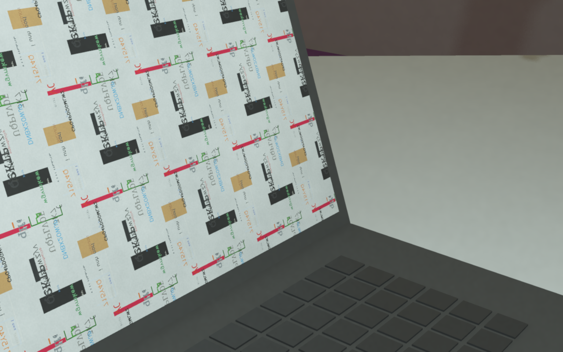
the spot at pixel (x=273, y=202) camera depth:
47 cm
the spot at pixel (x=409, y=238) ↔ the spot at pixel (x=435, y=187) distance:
9 cm
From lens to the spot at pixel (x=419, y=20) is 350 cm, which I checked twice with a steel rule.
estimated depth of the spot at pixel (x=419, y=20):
350 cm
